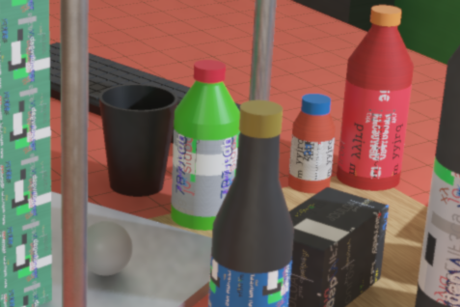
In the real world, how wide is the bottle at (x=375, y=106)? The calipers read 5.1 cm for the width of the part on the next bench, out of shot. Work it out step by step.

Distance from the camera ≈ 131.4 cm
Opposite edges: (345, 94), (409, 101)
Span in the image = √((409 - 345)² + (101 - 94)²) = 64 px
Focal length ≈ 1270 px
Actual span = distance from the camera × span in the image / focal length = 131.4 × 64 / 1270 = 6.6 cm
